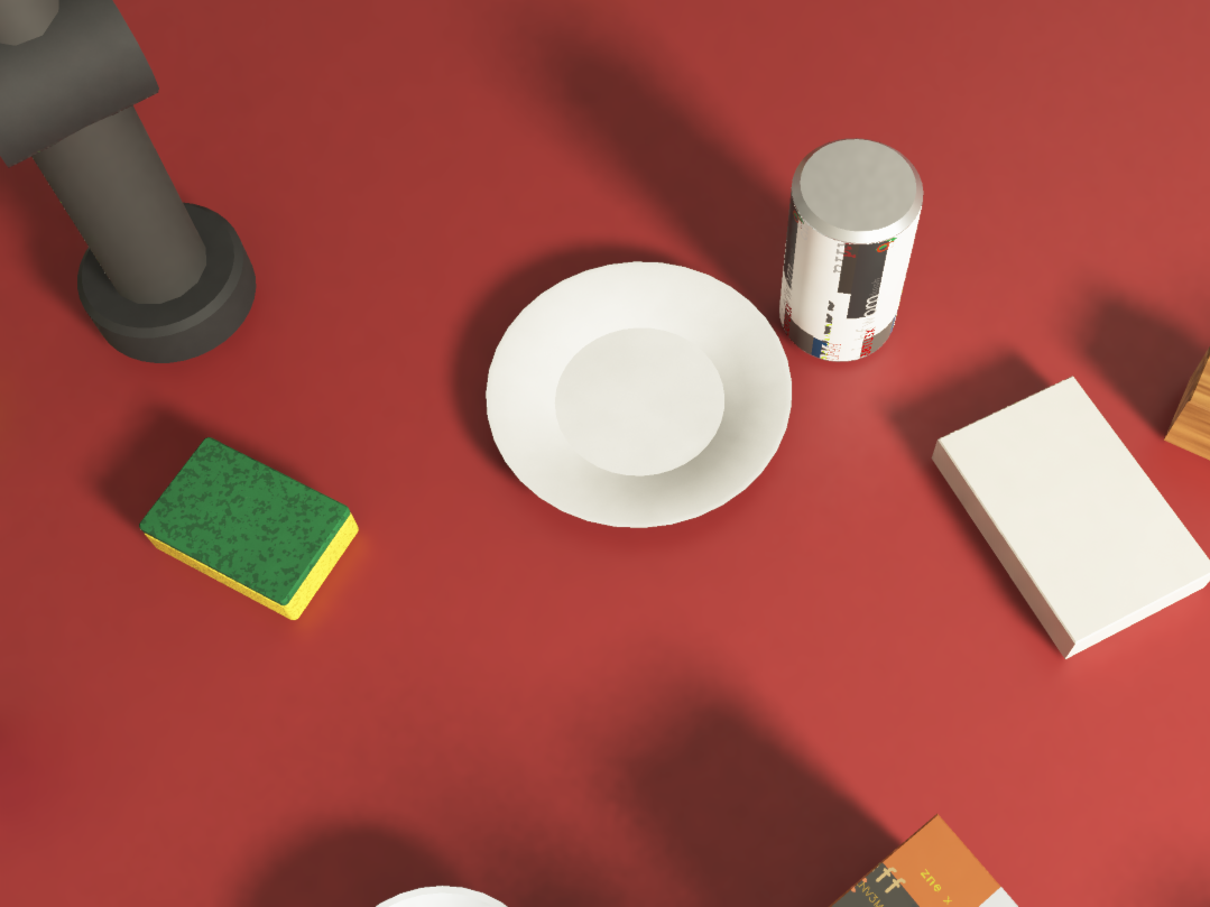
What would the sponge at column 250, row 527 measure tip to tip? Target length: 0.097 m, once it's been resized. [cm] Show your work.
Distance from the camera ≈ 73.8 cm
Opposite edges: (169, 483), (331, 569)
Size in the image = √((331 − 169)² + (569 − 483)²) = 183 px
Focal length ≈ 1430 px
Actual size = distance from the camera × size in the image ÷ focal length = 73.8 × 183 ÷ 1430 = 9.4 cm
